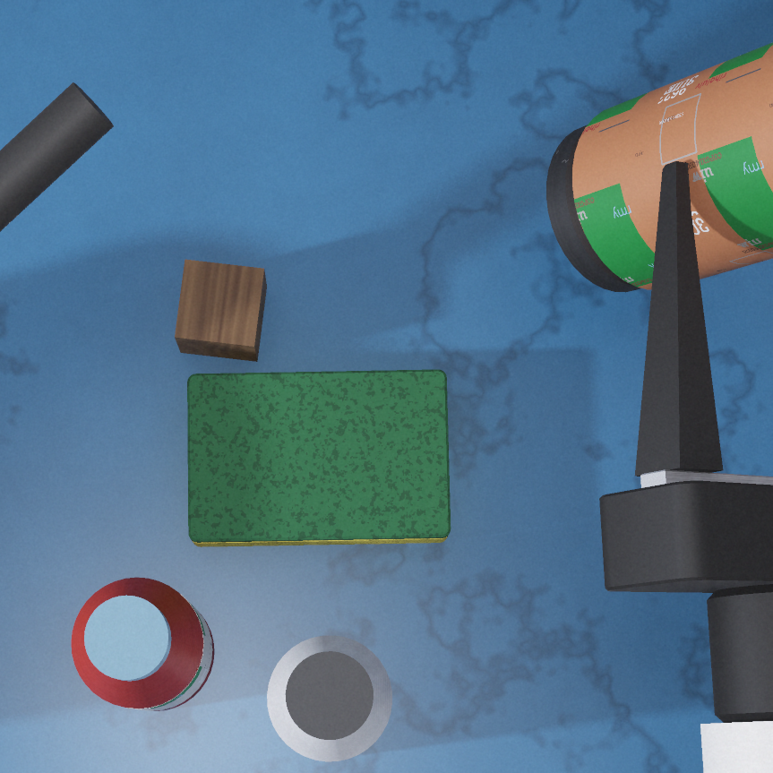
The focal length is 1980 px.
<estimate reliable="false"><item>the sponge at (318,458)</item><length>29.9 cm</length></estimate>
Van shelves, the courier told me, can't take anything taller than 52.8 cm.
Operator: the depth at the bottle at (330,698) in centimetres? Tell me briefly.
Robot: Depth: 67.4 cm.
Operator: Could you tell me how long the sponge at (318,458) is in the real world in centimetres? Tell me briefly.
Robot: My estimate is 10.6 cm.
